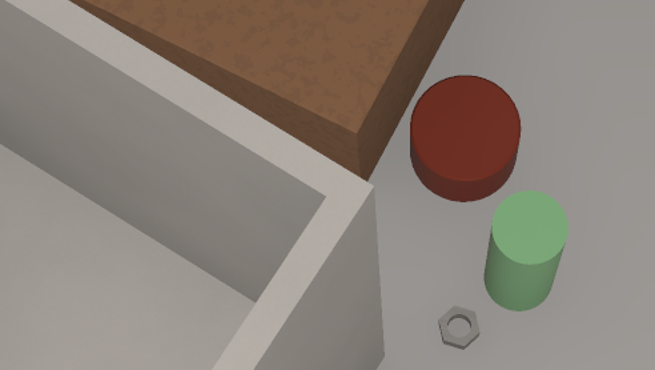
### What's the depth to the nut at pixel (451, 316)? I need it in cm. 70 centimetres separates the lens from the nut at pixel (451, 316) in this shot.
70

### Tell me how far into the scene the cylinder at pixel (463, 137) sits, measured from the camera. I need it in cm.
69.4

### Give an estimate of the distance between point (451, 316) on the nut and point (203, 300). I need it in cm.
8.6

